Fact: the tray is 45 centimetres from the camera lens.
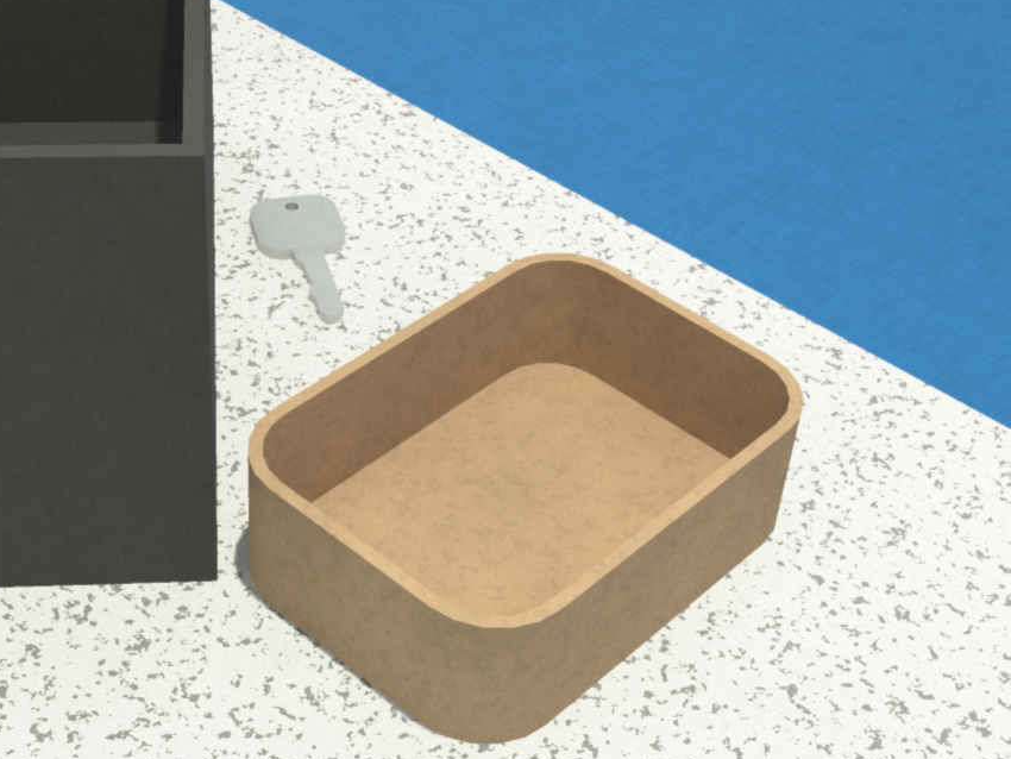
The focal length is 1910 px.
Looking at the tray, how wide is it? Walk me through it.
Depth = 45.0 cm (your figure)
Edge pixels: (319, 642), (706, 319)
Span in the image = √((706 − 319)² + (642 − 319)²) = 504 px
Real span = depth × span in the image / focal length = 45.0 × 504 / 1910 = 11.9 cm
